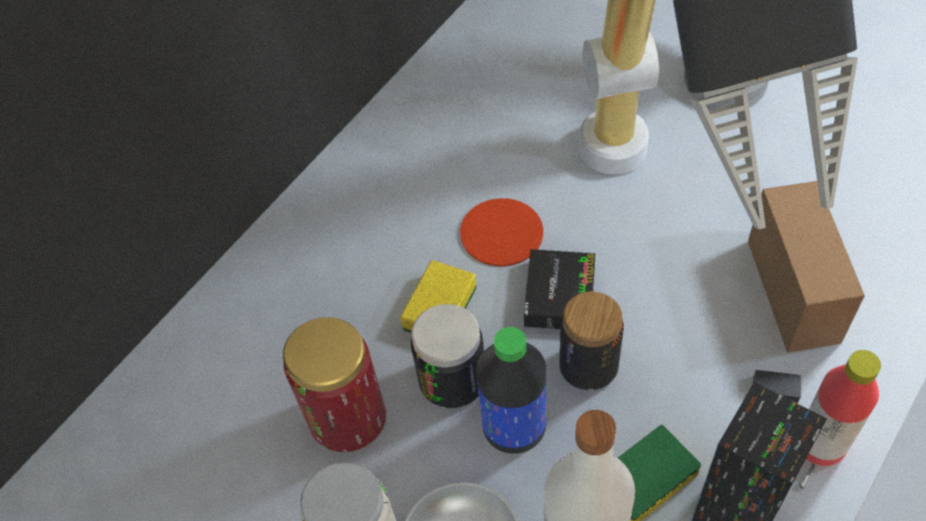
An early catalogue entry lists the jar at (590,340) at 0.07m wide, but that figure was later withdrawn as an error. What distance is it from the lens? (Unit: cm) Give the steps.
Physical size ≈ 6.2 cm
Edges: (560, 339), (621, 342)
Size in the image = √((621 - 560)² + (342 - 339)²) = 61 px
Focal length ≈ 1020 px
Depth = focal length · physical size / size in the image = 1020 · 6.2 / 61 = 103.7 cm
